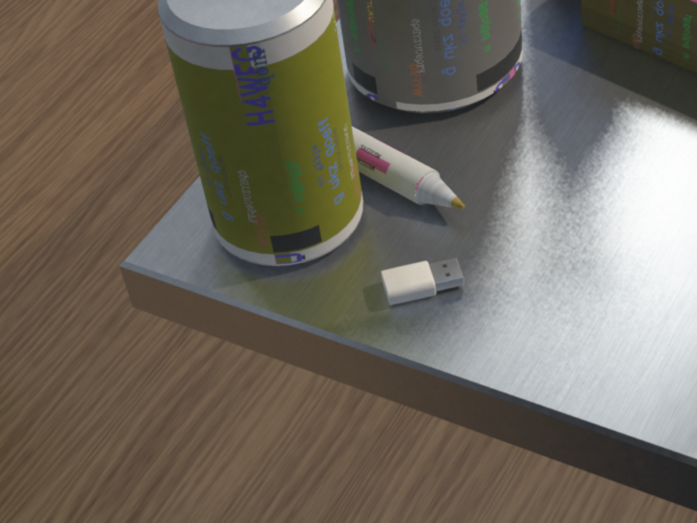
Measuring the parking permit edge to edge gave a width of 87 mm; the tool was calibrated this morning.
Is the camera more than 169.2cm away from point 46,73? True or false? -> True.
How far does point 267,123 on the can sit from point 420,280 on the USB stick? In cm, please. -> About 9.1cm.
